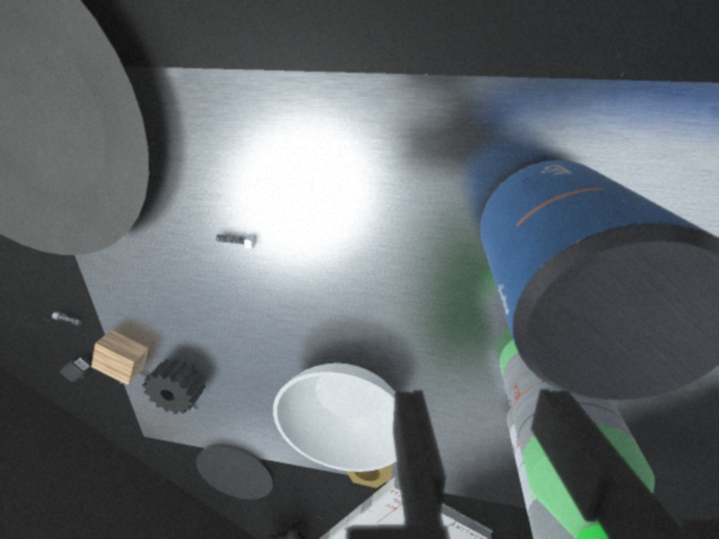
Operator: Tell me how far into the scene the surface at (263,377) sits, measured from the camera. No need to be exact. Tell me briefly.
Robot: 33cm or so.
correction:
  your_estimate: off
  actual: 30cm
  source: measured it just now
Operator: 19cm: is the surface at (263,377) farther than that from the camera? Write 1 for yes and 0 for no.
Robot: 1
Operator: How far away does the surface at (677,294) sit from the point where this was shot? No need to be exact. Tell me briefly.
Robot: That's 11cm.
